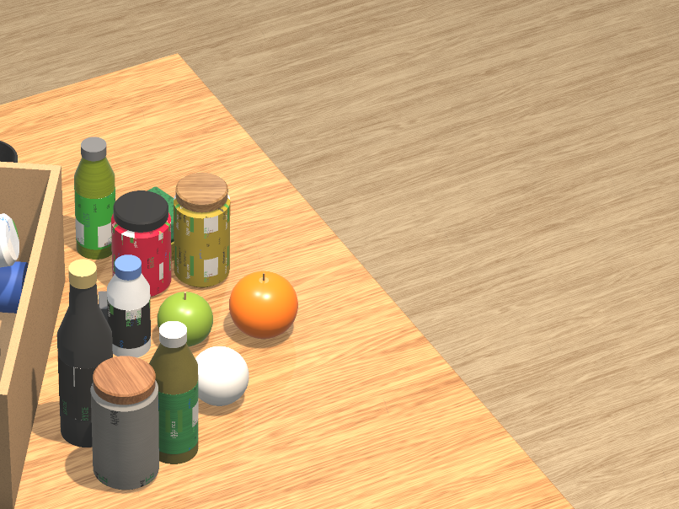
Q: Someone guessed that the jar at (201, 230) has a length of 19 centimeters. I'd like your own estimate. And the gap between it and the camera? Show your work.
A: Real size ≈ 13.6 cm
Endpoints: (201, 173), (201, 286)
Size in the image = 286 − 173 = 113 px
Focal length ≈ 3180 px
Depth = focal length × real size ÷ size in the image = 3180 × 13.6 ÷ 113 = 382.7 cm
